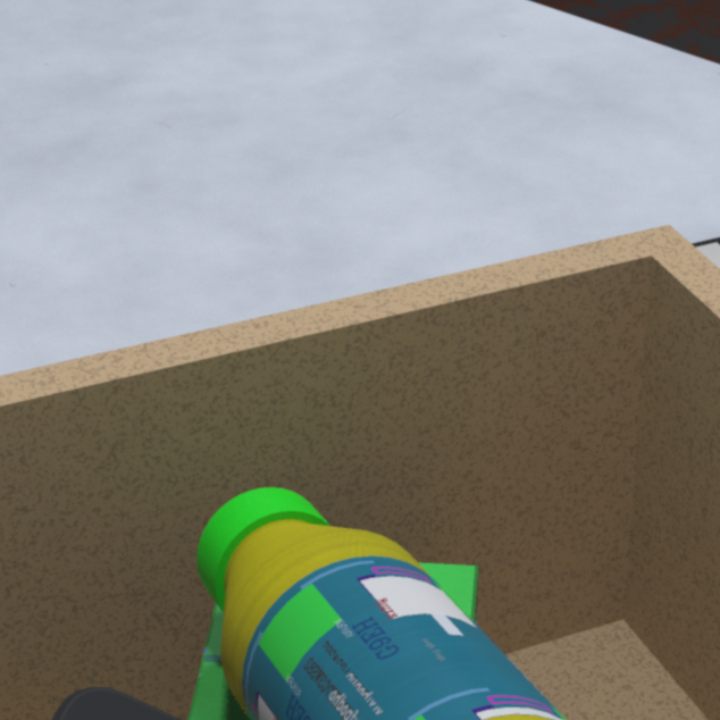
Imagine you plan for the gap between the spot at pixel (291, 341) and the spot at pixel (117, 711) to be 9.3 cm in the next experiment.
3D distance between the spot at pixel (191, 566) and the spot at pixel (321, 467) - 4 cm
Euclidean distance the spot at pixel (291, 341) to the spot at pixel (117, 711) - 11.9 cm
